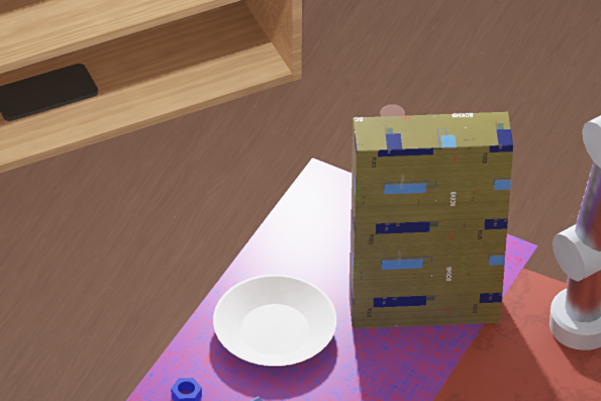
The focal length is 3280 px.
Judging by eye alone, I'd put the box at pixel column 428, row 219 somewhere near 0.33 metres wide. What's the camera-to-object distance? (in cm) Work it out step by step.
Physical size ≈ 18.7 cm
Edge pixels: (350, 218), (508, 222)
Size in the image = √((508 - 350)² + (222 - 218)²) = 158 px
Depth = focal length × physical size / size in the image = 3280 × 18.7 / 158 = 388.2 cm
